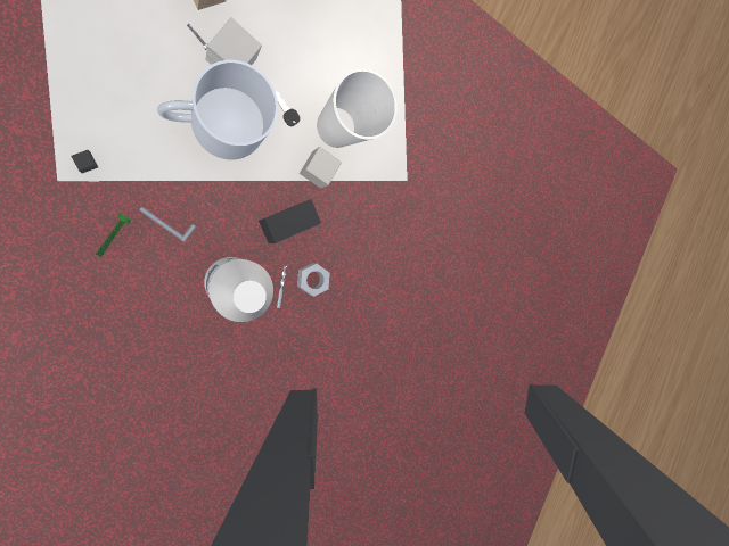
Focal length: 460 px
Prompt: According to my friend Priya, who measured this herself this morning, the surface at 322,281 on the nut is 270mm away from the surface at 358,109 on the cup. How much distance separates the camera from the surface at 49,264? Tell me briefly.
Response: Depth: 584mm.

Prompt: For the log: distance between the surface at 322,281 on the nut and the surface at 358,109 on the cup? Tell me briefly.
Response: 270mm

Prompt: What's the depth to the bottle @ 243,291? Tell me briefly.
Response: That's 477mm.

